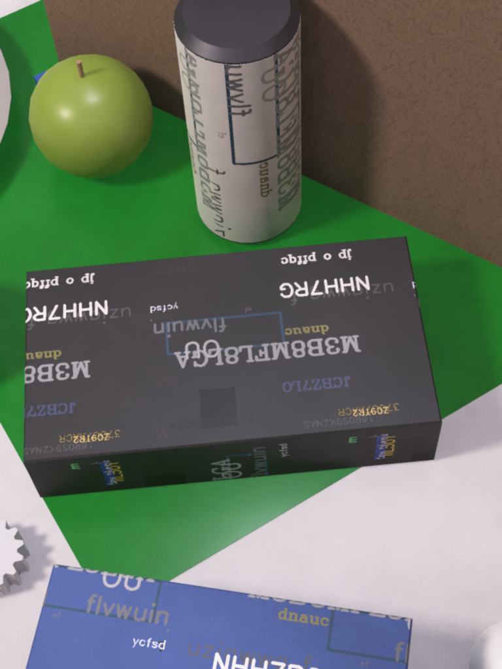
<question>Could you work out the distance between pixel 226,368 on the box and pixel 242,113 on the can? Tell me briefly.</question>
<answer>About 11 cm apart.</answer>
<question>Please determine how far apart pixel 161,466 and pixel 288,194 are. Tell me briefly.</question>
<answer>14.9 cm</answer>
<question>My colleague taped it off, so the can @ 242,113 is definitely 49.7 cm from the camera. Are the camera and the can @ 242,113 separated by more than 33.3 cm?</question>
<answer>Yes.</answer>
